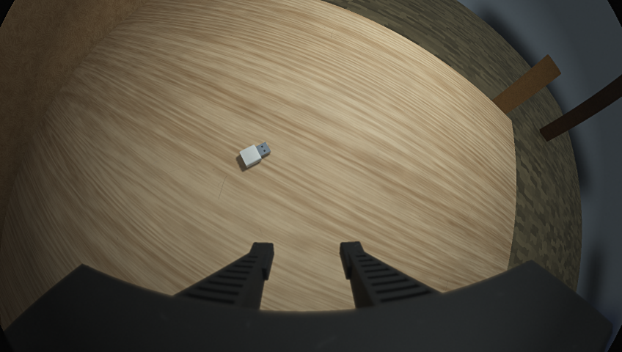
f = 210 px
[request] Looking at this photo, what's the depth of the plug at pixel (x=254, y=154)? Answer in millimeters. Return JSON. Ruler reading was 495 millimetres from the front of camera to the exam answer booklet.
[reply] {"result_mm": 209}
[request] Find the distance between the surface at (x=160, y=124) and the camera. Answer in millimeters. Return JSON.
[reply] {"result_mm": 209}
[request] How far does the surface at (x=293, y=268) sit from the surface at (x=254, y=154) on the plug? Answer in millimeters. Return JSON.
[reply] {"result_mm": 118}
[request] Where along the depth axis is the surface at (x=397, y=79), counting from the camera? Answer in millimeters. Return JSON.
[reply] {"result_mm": 283}
